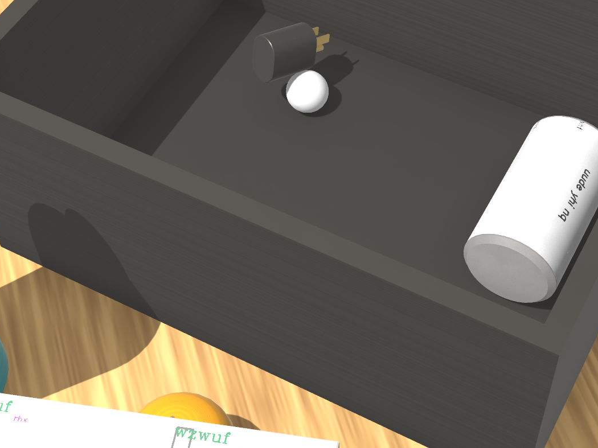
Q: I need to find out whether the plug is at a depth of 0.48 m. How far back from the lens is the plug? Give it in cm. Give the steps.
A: Physical span: about 3.4 cm
Endpoints: (283, 28), (298, 72)
Apparent span = sqrt((298 - 283)^2 + (72 - 28)^2) = 46 px
Focal length: about 1230 px
Distance = focal length * physical span / apparent span = 1230 * 3.4 / 46 = 90.9 cm
